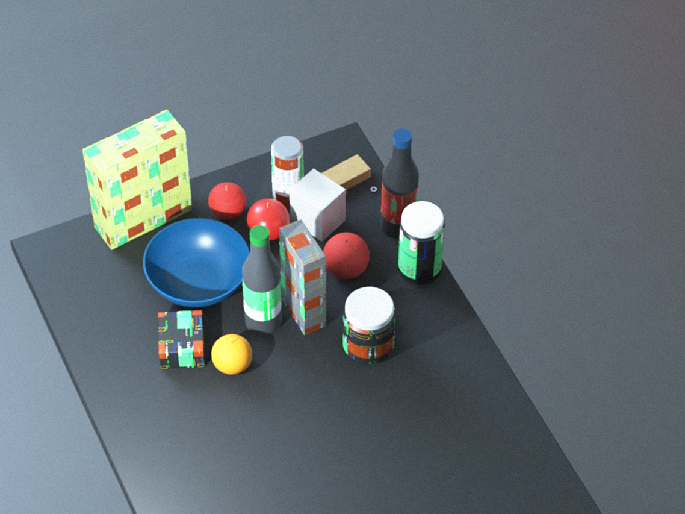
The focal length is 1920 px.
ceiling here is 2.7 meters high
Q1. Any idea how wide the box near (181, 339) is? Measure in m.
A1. Just about 0.07 meters.

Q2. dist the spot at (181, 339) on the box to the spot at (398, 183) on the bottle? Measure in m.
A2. About 0.44 meters.

